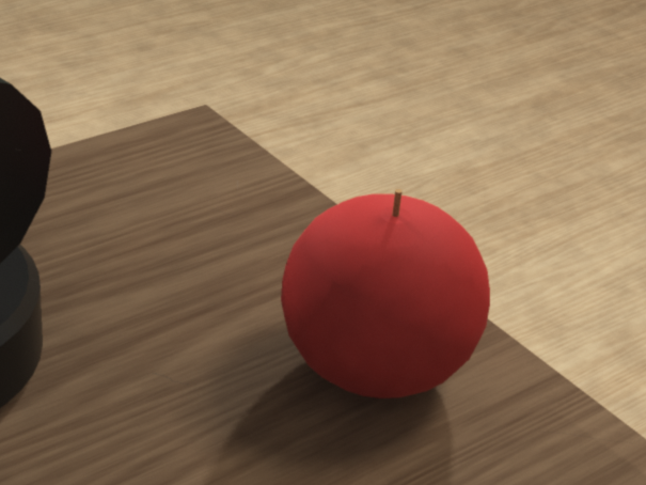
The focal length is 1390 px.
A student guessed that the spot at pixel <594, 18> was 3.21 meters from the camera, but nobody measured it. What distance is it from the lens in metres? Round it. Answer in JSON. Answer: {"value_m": 2.8}
